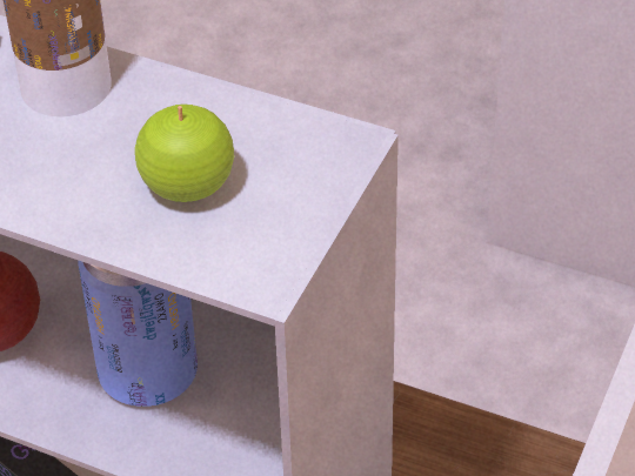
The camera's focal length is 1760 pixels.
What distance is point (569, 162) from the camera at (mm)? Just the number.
2674
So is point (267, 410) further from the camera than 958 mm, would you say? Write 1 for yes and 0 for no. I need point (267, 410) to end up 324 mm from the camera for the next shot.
1.
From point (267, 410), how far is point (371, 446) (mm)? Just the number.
90
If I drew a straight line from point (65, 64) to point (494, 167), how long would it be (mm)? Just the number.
1698
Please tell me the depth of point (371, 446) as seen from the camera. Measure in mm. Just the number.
1297
